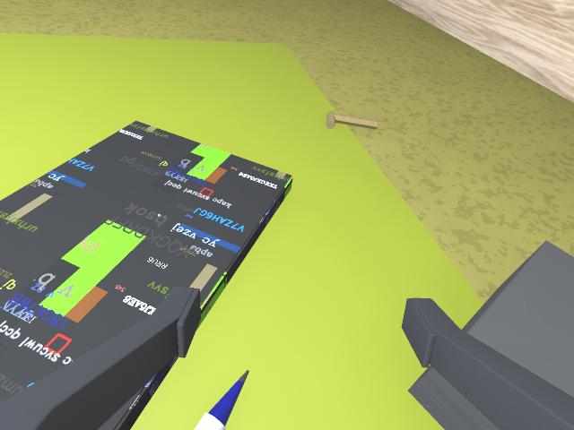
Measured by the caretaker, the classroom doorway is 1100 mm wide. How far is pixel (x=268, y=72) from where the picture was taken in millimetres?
363
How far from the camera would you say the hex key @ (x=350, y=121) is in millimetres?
294
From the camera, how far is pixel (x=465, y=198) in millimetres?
241
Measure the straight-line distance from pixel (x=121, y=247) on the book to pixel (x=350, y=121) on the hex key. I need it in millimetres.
217
